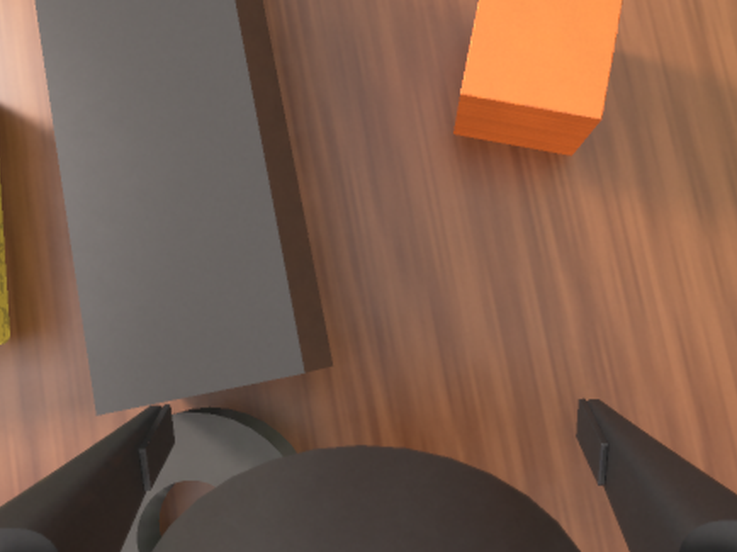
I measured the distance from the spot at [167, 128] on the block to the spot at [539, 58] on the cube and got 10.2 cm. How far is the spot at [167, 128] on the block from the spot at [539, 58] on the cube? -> 10.2 cm.
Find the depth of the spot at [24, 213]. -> 24.6 cm.
